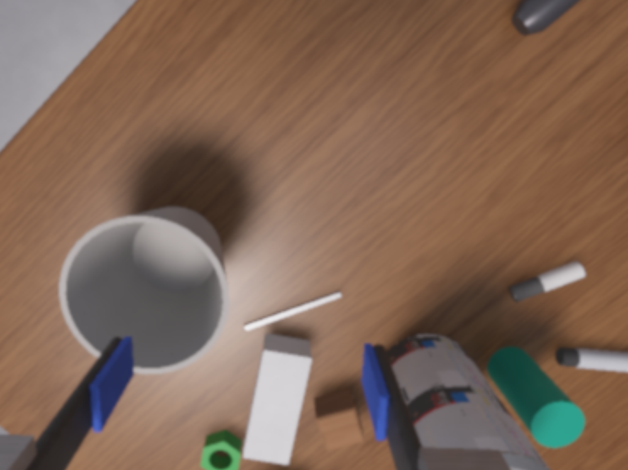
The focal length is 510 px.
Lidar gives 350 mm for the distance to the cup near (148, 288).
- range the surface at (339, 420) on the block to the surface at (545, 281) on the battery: 174 mm
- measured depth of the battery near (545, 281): 367 mm
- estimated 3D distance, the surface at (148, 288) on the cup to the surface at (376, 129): 191 mm
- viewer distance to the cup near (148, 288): 350 mm
